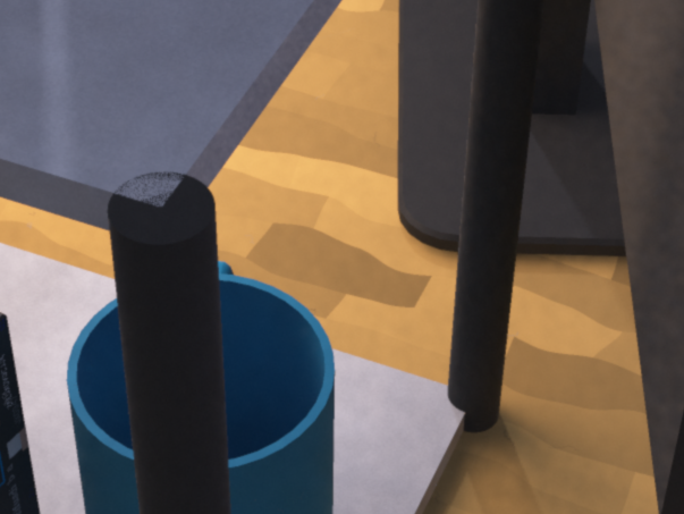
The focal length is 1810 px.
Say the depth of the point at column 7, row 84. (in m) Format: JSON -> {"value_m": 0.369}
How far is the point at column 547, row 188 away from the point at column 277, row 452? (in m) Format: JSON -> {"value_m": 0.282}
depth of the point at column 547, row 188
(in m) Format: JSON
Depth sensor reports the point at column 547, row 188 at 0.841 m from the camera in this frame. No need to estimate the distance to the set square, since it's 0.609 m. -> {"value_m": 0.841}
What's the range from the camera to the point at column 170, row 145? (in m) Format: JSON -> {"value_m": 0.384}
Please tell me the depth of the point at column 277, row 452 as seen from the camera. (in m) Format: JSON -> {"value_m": 0.575}
